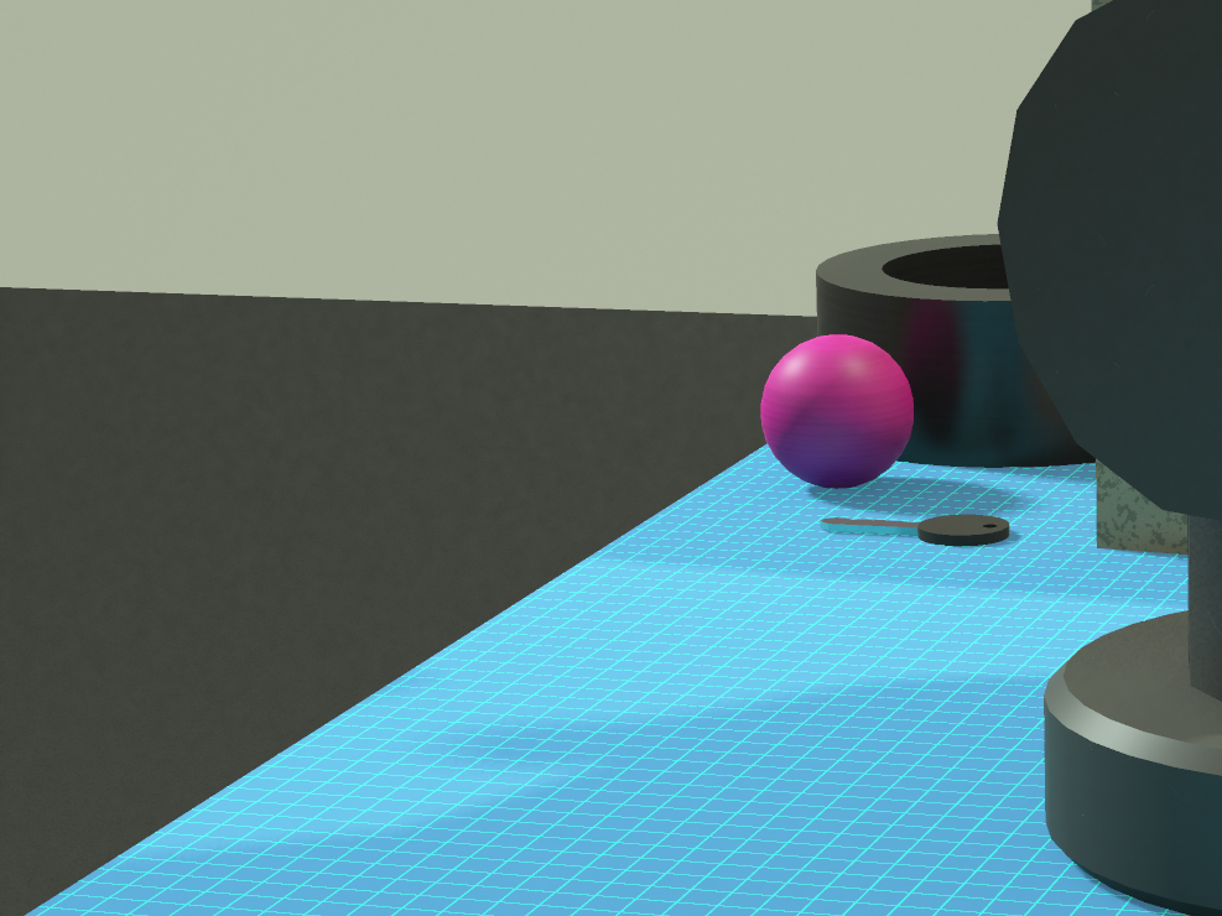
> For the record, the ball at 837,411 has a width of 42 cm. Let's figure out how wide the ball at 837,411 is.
It looks closer to 42 millimetres, so I'd double-check that 42 cm.
